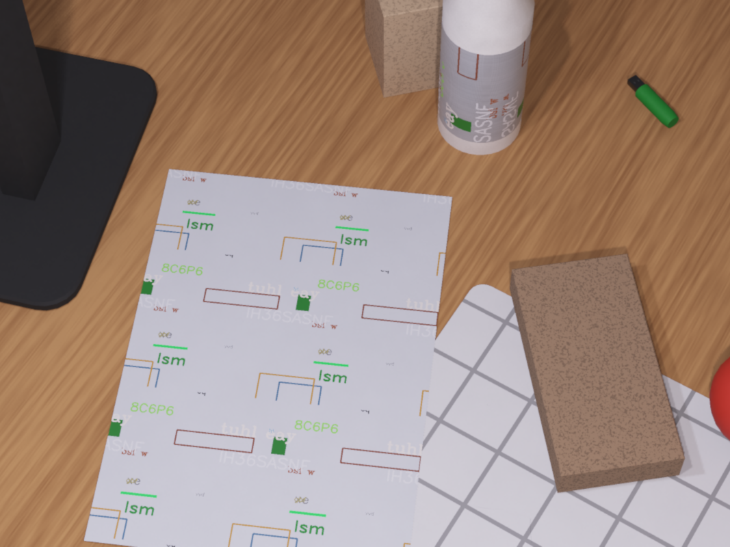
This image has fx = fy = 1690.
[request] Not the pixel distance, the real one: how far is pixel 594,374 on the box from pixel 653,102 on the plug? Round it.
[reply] 0.25 m.
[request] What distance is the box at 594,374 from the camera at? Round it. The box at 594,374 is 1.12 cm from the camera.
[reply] About 1.12 m, going by the photo. Is 1.12 cm a typo?
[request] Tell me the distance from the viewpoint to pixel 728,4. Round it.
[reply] 1.33 m.
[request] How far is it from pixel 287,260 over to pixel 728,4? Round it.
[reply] 0.42 m.
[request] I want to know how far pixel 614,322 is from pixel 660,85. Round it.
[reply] 0.23 m.
